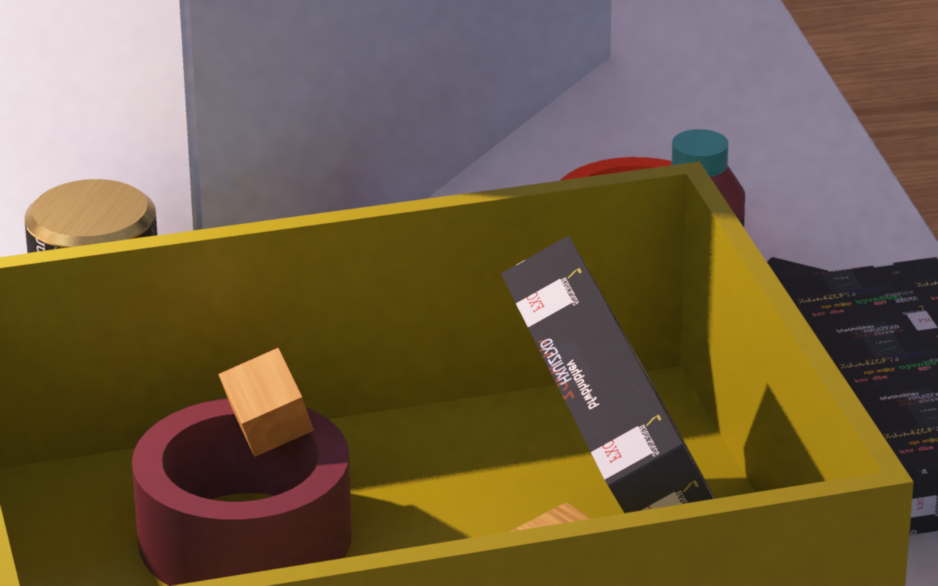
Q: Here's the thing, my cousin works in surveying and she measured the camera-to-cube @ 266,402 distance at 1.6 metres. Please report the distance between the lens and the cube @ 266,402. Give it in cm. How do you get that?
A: Distance = 160.0 cm (as stated)
So the depth is 160.0 cm.
